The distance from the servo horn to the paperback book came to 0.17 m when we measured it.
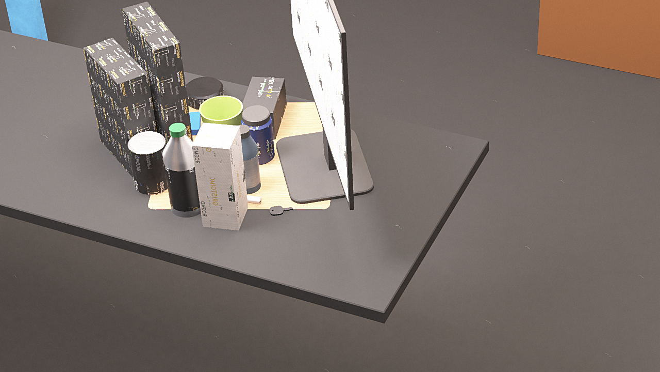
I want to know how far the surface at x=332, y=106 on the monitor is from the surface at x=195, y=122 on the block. roughly 0.51 m
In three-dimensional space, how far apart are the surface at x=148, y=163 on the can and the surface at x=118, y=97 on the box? roughly 0.14 m
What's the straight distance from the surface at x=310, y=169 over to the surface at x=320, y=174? roughly 0.03 m
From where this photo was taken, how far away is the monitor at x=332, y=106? roughly 2.5 m
